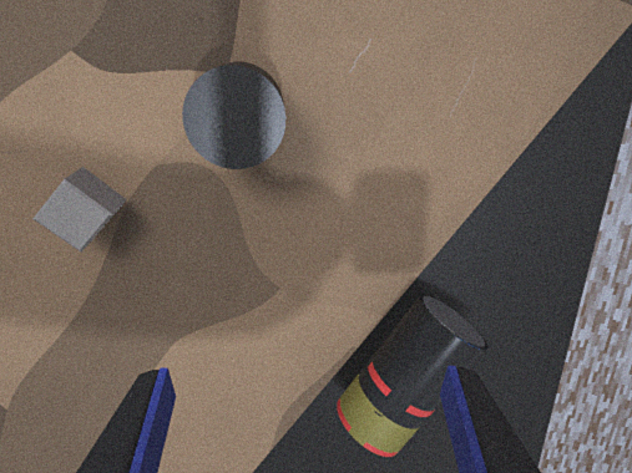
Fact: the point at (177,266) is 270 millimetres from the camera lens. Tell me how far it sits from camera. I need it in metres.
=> 0.27
